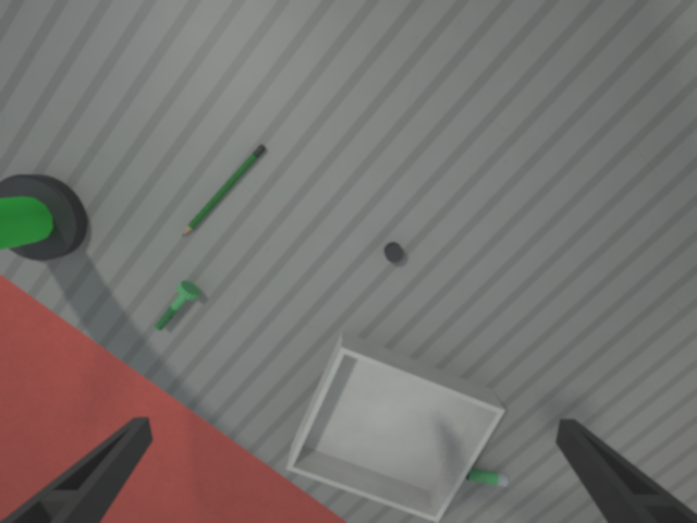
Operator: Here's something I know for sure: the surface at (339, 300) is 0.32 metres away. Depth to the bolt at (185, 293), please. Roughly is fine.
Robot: 0.3 metres from the camera.
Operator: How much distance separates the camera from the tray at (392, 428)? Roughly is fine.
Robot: That's 0.35 metres.
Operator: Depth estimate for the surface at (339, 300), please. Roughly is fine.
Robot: You said it's 0.32 metres.
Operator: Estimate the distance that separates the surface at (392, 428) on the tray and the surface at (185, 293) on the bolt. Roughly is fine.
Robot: Straight line: 0.23 metres.
